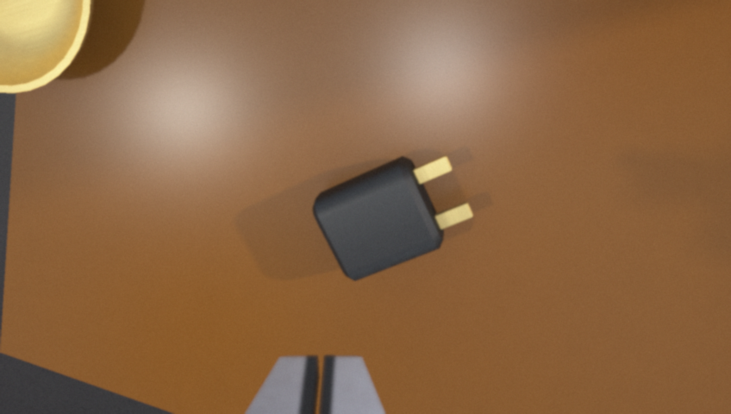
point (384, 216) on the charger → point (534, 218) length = 6.9 centimeters.
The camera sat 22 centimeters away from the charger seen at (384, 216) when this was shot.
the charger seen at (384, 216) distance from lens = 22 centimeters.
